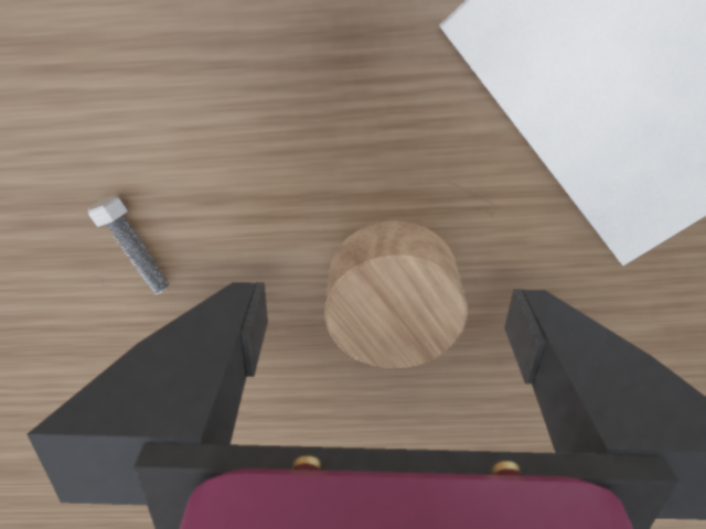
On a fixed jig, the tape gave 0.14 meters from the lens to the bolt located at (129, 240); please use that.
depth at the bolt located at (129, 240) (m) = 0.14
